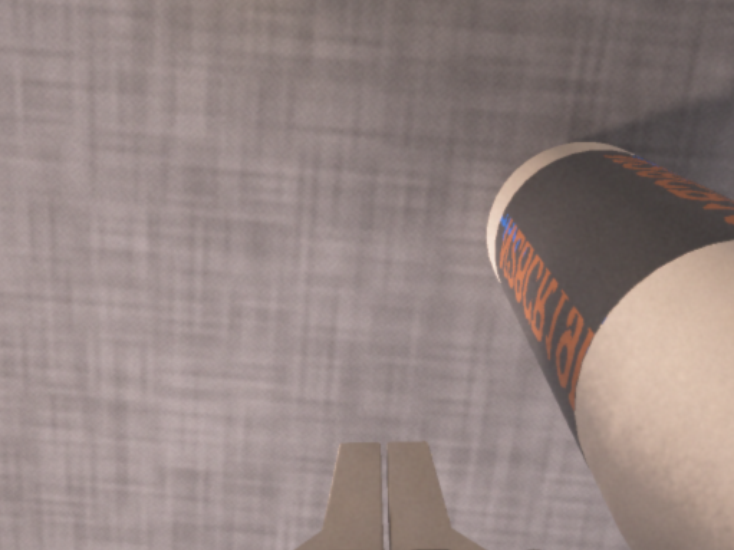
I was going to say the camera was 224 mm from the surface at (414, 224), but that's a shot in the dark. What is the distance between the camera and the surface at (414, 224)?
203 mm.
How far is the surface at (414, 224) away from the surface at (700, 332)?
120 mm.
